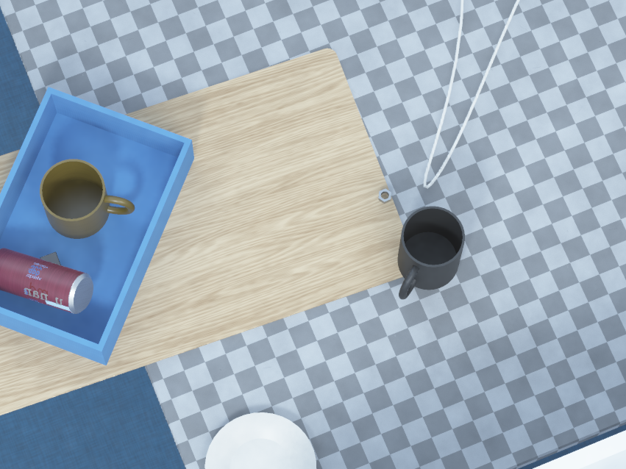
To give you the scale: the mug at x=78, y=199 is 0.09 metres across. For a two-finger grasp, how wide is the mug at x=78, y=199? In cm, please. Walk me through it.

True span ~ 9.0 cm, as given
Answer: 9.0 cm
